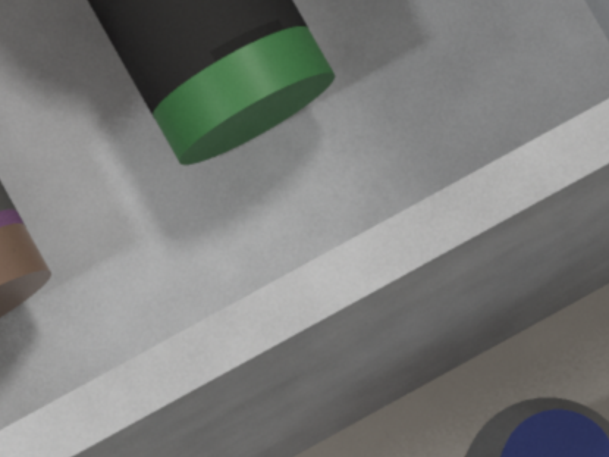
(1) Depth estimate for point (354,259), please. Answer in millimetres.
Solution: 1195 mm from the camera.
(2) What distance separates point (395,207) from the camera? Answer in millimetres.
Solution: Roughly 1419 mm.
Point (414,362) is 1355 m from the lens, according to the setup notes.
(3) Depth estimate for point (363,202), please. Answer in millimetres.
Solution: Its depth is about 1419 mm.
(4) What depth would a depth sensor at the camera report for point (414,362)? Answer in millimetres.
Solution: About 1355 mm, going by the photo. Is 1355 m a typo?
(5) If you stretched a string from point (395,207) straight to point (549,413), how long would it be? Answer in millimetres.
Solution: Straight line: 129 mm.
